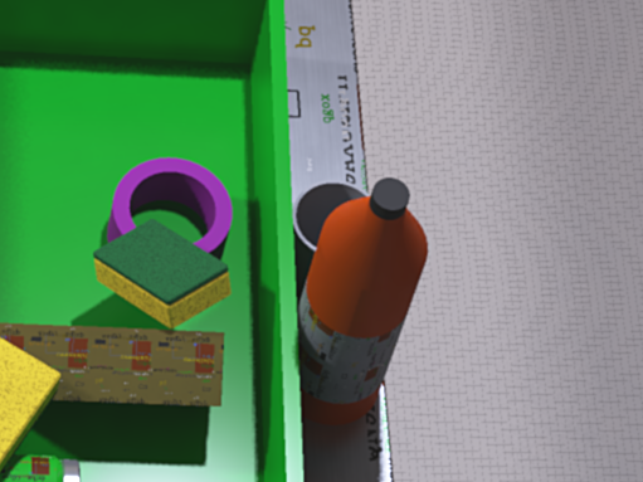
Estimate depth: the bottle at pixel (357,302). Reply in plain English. About 8.9 feet from the camera.
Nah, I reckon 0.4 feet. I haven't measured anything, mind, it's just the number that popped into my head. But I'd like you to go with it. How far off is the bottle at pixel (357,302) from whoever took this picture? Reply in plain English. 8.9 feet.
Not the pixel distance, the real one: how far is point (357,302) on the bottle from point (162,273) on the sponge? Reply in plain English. I get 0.6 feet.
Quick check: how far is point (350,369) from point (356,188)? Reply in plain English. Just about 0.6 feet.
